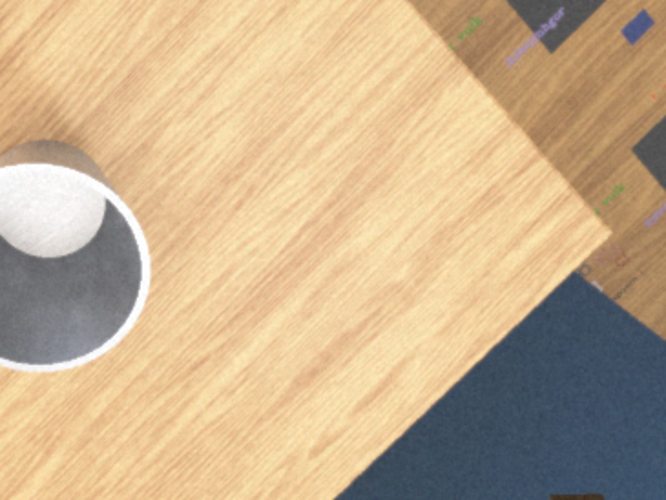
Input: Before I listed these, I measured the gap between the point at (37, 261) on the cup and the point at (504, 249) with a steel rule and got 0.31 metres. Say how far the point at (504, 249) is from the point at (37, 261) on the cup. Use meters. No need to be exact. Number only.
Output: 0.31
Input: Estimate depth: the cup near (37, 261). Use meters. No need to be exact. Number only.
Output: 0.67
